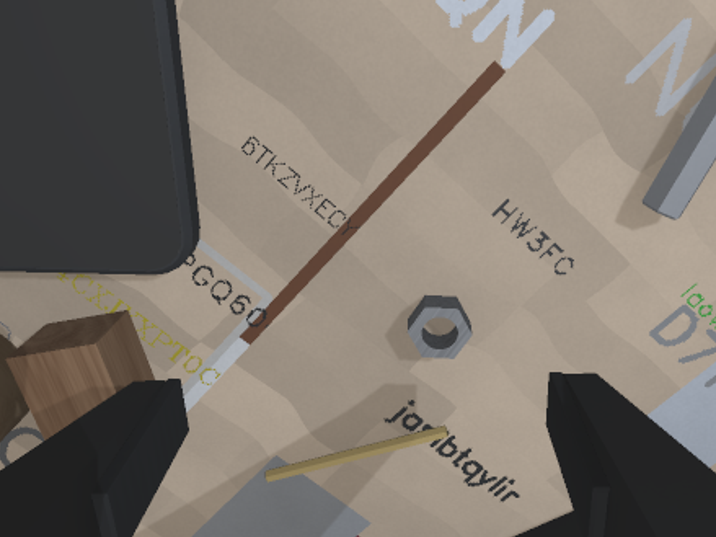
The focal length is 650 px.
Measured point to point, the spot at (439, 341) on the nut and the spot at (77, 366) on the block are 8 cm apart.
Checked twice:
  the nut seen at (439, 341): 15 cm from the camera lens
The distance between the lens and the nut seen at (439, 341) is 15 cm.
